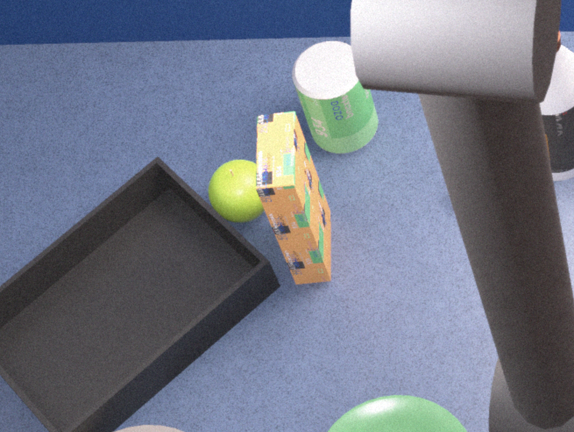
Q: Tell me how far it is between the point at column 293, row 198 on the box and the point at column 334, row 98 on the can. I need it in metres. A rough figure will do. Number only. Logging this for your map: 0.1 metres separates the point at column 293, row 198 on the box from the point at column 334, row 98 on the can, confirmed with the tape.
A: 0.1
